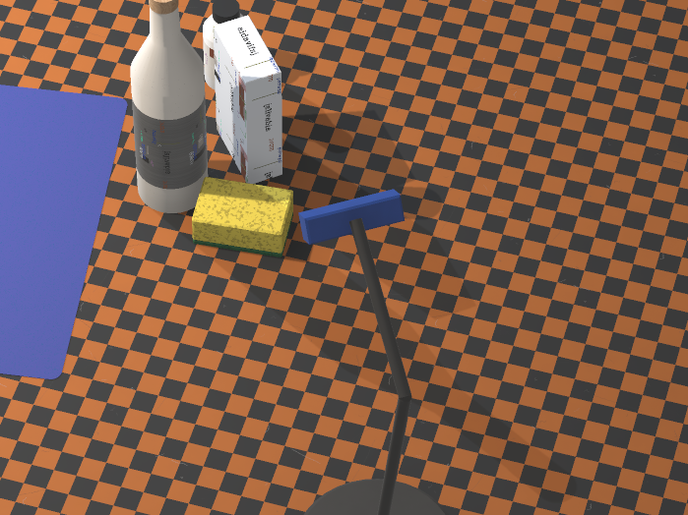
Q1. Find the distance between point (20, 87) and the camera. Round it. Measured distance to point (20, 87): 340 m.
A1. I think there's been a mix-up: it looks like 345 centimeters, not 340 m.

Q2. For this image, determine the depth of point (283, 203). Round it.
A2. 329 centimeters

